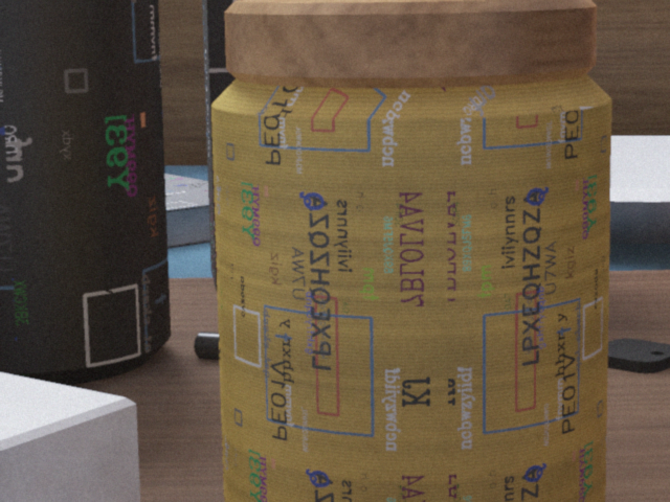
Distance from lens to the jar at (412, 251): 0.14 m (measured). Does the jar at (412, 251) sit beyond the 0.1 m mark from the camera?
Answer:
Yes
